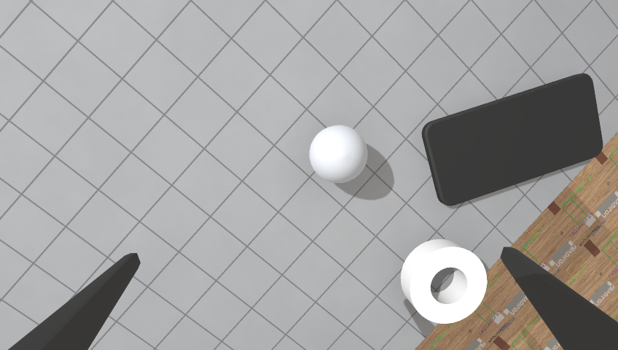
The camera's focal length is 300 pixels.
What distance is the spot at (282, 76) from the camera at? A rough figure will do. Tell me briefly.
The scene depth at the spot at (282, 76) is 0.23 m.
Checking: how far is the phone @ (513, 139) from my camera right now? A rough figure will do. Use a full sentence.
The distance between the lens and the phone @ (513, 139) is 0.25 m.
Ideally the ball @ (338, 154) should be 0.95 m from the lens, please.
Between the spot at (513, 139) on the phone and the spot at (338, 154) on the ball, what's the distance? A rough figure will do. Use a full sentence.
Between the spot at (513, 139) on the phone and the spot at (338, 154) on the ball, the distance is 0.16 m.
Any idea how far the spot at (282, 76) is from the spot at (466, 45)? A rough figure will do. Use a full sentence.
The straight-line distance between the spot at (282, 76) and the spot at (466, 45) is 0.15 m.
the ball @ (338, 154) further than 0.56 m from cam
Nope.
